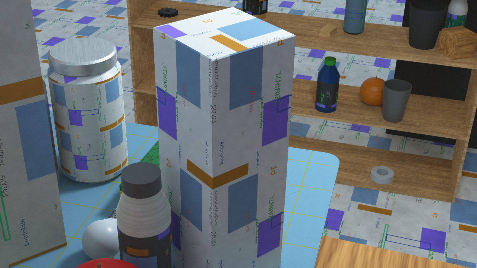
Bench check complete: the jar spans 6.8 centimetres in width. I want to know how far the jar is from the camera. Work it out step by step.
Real span = 6.8 cm (given)
Endpoints: (53, 115), (123, 105)
Span in pixels = √((123 - 53)² + (115 - 105)²) = 71 px
Focal length ≈ 660 px
Distance from the camera = focal length × real span / span in pixels = 660 × 6.8 / 71 = 63.2 cm
